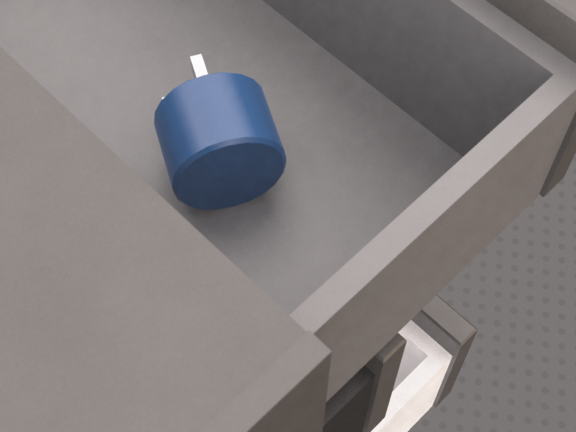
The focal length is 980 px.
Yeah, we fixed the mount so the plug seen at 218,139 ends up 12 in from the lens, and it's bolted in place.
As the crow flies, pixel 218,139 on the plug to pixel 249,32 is 3 in.
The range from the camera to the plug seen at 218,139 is 12 in.
